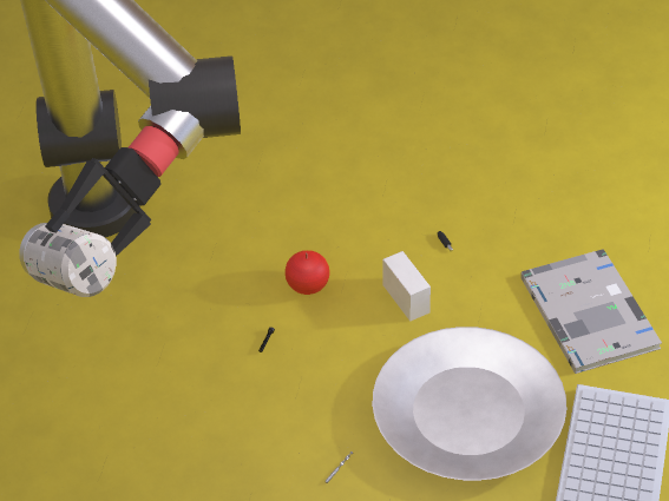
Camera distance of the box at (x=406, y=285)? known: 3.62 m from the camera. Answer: 3.62 m
